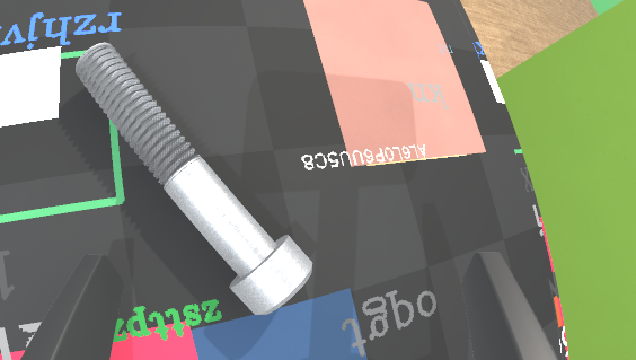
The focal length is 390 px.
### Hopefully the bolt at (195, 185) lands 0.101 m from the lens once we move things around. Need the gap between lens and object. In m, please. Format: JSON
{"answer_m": 0.109}

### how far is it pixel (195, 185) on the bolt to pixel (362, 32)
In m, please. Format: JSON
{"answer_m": 0.124}

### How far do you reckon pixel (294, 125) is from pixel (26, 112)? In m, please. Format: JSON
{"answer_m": 0.103}

